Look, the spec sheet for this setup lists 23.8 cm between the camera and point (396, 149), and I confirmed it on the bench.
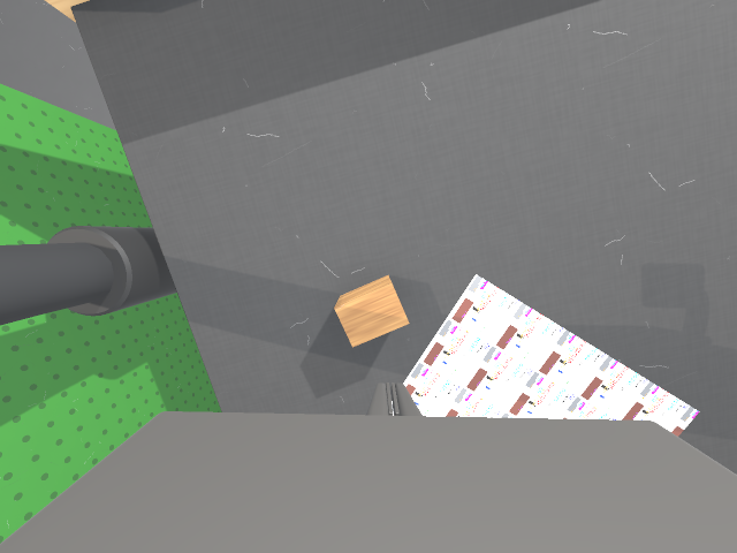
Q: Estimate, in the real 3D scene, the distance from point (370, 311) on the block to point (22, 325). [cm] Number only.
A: 32.4
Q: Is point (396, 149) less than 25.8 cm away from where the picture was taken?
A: Yep.
